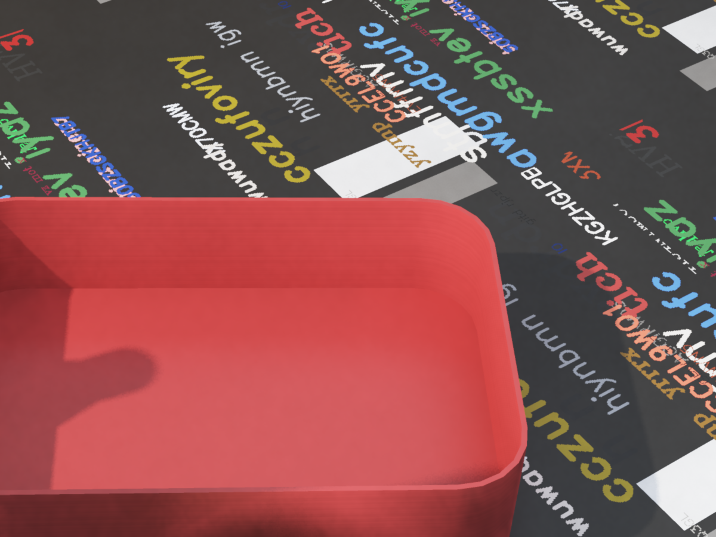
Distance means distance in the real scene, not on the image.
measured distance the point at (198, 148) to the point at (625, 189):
26.9 cm.
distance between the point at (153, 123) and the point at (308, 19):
15.7 cm.
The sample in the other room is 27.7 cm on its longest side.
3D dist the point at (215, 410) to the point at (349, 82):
30.6 cm.
